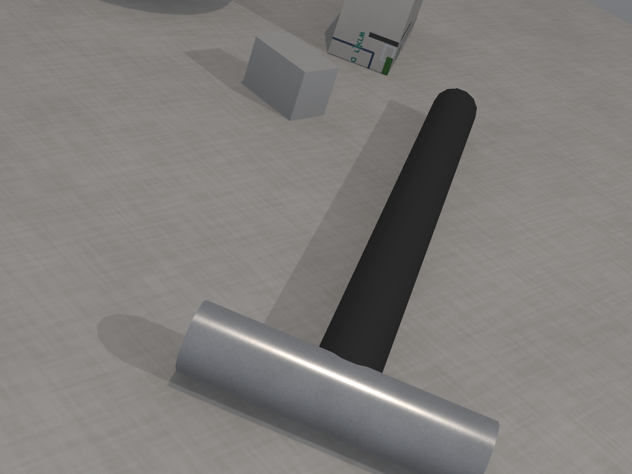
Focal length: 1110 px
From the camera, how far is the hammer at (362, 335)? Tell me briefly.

The distance from the camera to the hammer at (362, 335) is 400 mm.

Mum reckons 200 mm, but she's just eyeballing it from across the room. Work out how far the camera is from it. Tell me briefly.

The hammer at (362, 335) sits 400 mm from the camera.

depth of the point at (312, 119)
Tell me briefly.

The point at (312, 119) is at a depth of 594 mm.

